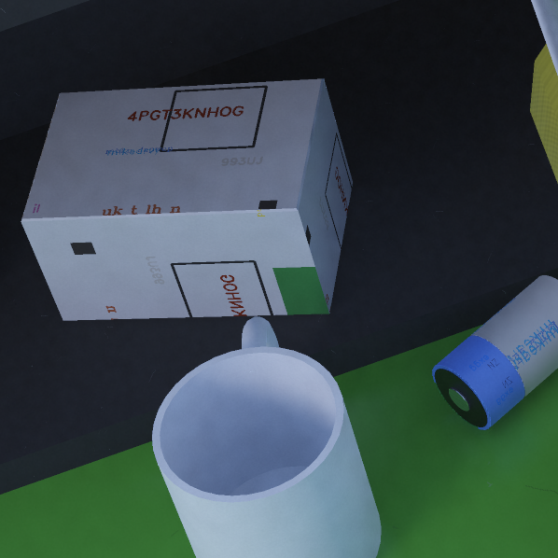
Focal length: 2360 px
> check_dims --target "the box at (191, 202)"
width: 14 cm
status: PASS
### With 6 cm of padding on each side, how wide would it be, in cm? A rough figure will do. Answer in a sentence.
Going by the figure you gave, it's 26 cm.

